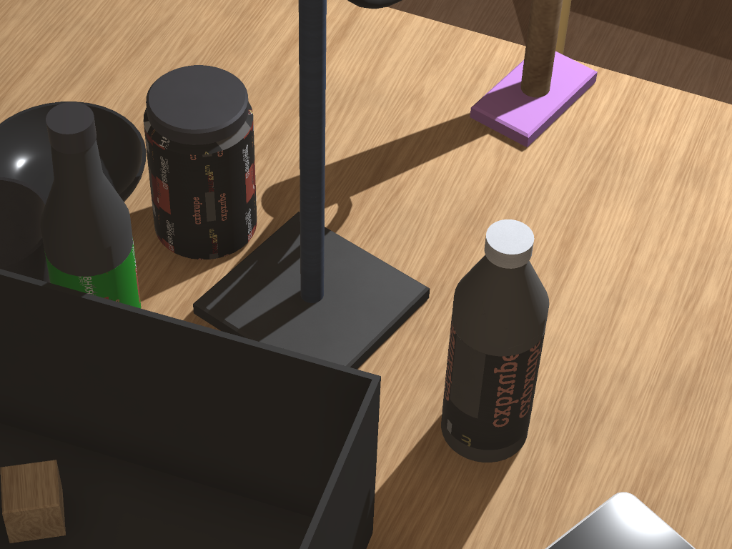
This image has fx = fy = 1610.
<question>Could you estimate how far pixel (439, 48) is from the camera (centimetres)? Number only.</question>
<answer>142.2</answer>
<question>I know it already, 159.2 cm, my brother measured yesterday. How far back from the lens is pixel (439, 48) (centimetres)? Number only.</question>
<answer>159.2</answer>
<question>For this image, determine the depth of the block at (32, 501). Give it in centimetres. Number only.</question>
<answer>117</answer>
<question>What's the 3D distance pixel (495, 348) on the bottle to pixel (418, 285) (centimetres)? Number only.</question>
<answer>21.4</answer>
